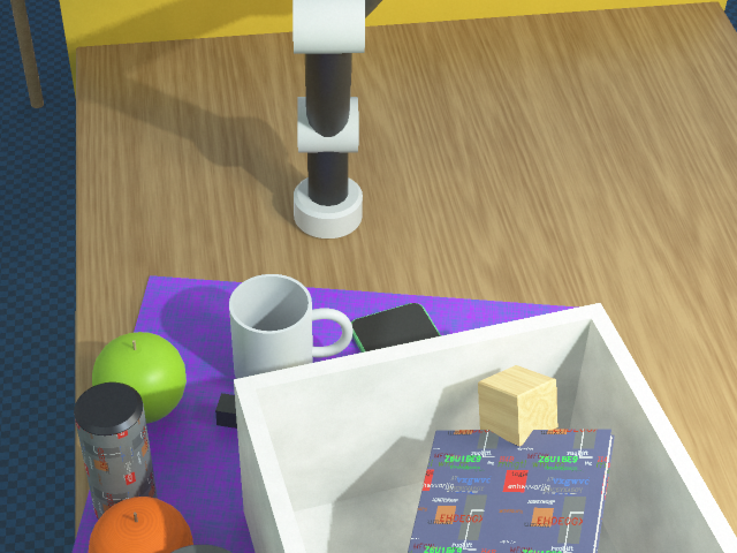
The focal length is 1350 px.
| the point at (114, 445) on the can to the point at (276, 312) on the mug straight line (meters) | 0.256 |
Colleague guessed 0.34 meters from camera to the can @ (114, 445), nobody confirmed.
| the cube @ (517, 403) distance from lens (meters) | 1.007 |
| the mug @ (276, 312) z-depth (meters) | 1.245 |
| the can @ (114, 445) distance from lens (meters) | 1.035 |
